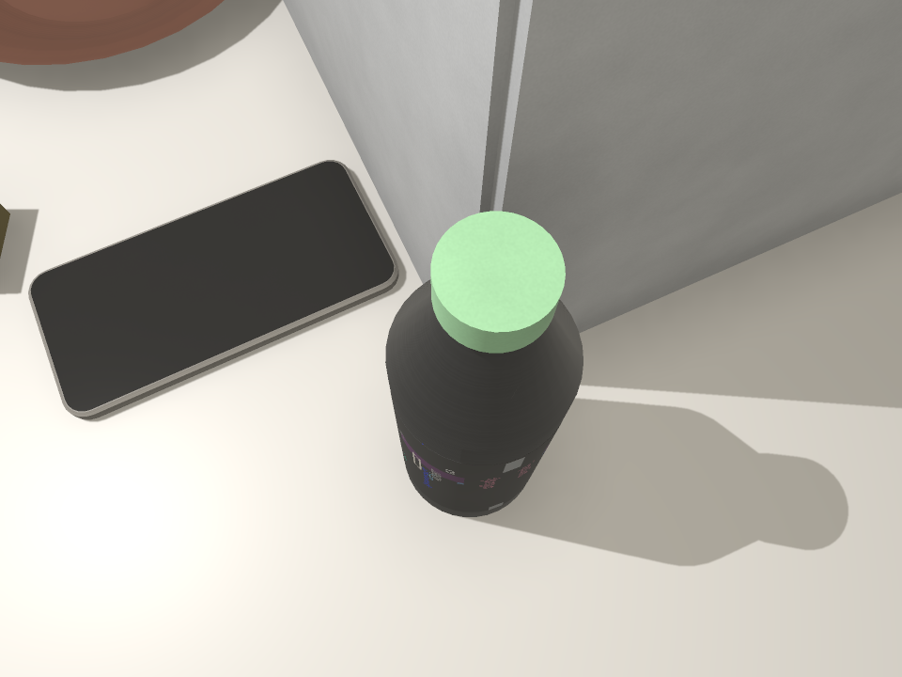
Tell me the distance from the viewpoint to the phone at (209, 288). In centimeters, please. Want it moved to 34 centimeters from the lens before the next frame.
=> 35.2 centimeters
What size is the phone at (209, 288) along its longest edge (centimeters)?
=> 16 centimeters
